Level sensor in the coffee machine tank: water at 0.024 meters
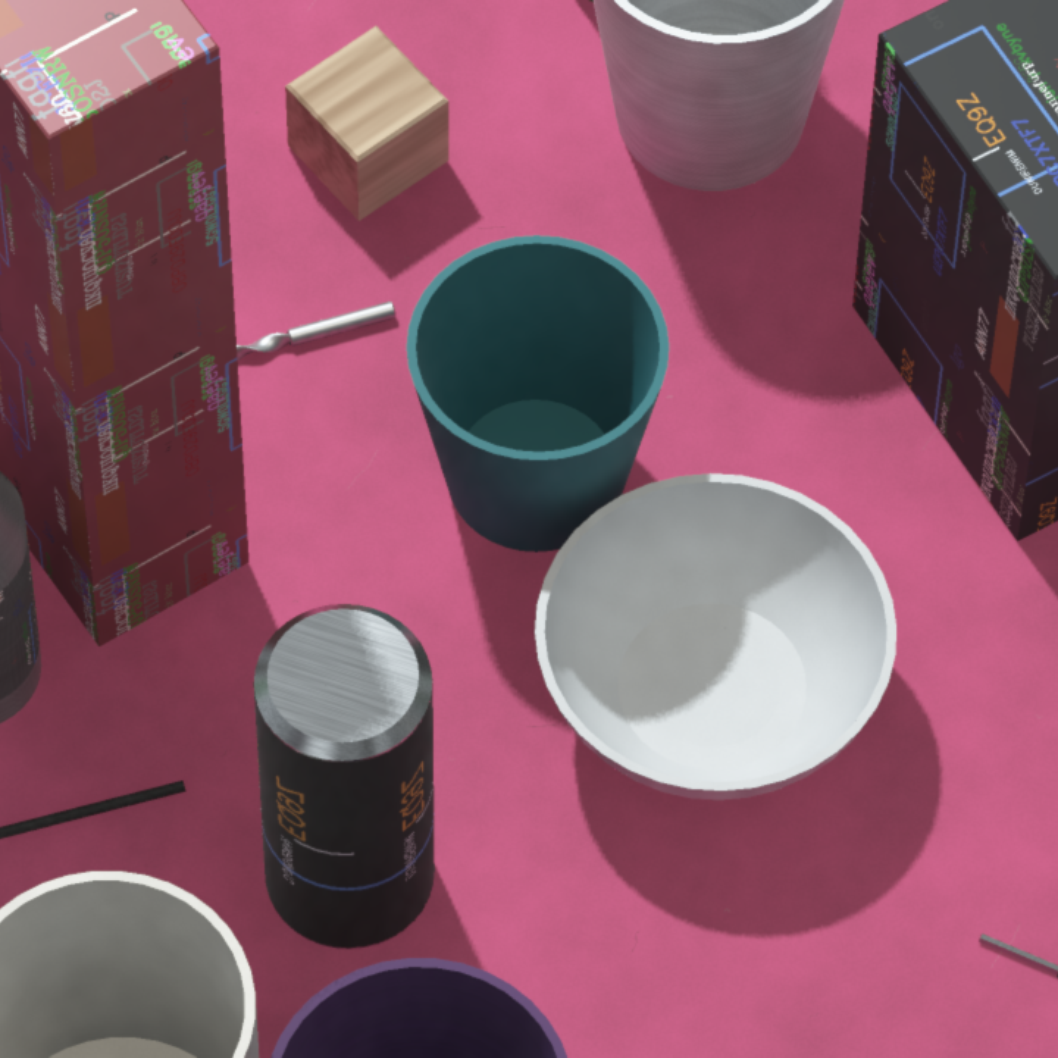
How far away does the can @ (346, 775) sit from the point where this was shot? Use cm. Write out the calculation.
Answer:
True span: about 5.2 cm
Opposite edges: (258, 777), (433, 775)
Apparent span = sqrt((433 - 258)^2 + (777 - 775)^2) = 175 px
Focal length: about 6660 px
Depth = focal length * true span / apparent span = 6660 * 5.2 / 175 = 197.9 cm
